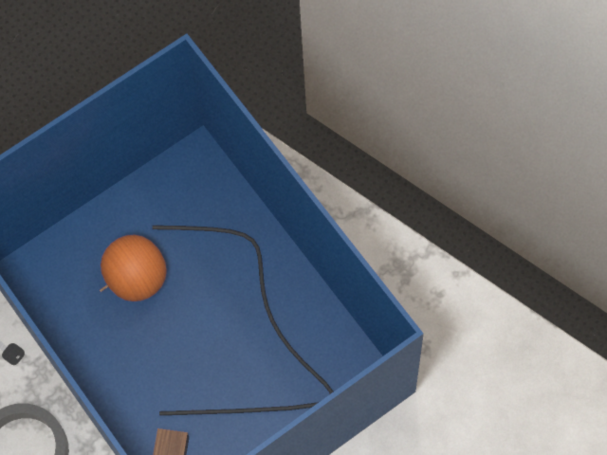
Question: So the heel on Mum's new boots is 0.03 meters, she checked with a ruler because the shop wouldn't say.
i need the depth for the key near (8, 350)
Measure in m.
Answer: 1.84 meters

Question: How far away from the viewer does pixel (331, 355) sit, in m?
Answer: 1.83 meters

